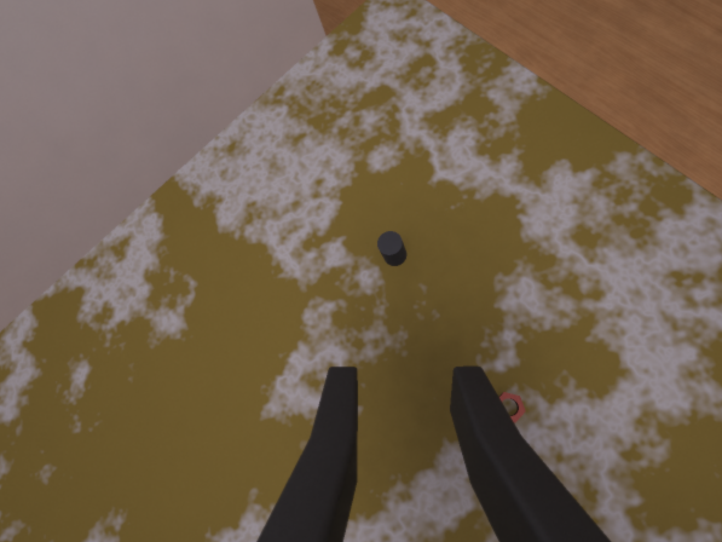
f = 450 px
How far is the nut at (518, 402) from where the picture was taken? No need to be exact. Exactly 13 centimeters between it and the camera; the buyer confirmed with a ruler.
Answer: 13 centimeters
